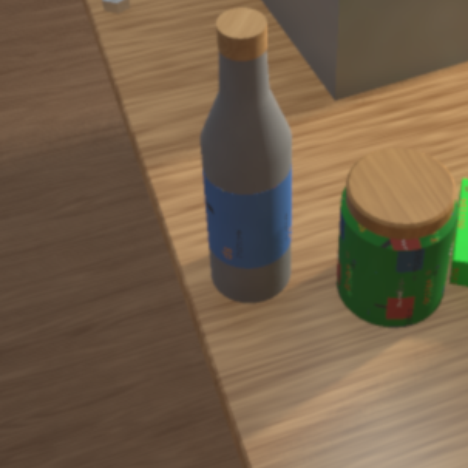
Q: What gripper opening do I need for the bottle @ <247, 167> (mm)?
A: Approximately 58 mm.
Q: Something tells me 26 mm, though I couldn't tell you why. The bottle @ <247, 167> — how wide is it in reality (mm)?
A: Approximately 58 mm.
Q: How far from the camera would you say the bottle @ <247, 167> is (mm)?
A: Approximately 616 mm.
